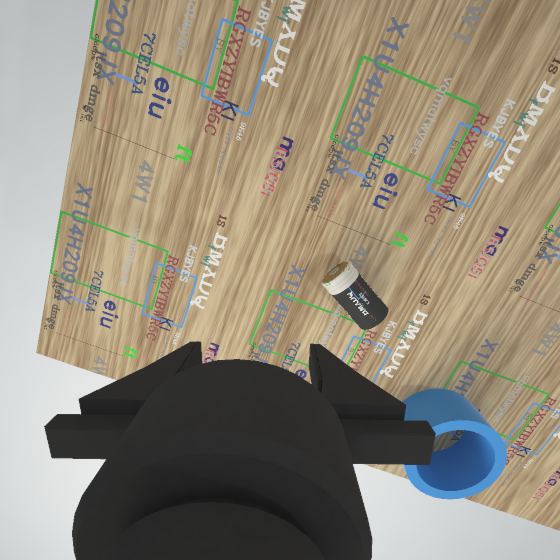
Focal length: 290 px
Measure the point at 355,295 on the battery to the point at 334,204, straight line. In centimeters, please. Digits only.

8.7

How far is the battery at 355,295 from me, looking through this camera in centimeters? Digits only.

26.1

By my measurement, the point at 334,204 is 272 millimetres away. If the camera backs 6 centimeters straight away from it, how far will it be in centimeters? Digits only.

33.2

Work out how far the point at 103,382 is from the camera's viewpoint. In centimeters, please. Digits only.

118.6

